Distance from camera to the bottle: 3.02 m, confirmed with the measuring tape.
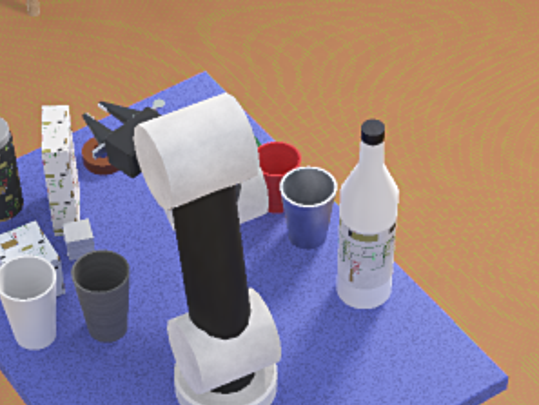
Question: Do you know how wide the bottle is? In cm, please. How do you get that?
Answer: Depth = 302.0 cm (given)
Edges: (339, 213), (397, 215)
Apparent size = √((397 - 339)² + (215 - 213)²) = 58 px
Focal length ≈ 1670 px
True size = depth × apparent size / focal length = 302.0 × 58 / 1670 = 10.5 cm
